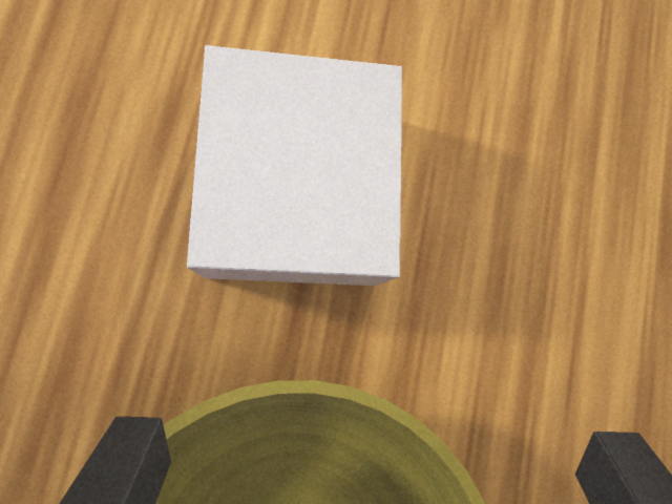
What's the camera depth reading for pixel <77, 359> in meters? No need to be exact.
about 0.13 m
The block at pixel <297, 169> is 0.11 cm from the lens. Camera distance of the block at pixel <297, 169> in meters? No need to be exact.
Roughly 0.11 m. The 0.11 cm figure must have the wrong number or unit.
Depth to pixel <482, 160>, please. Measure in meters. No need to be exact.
about 0.15 m
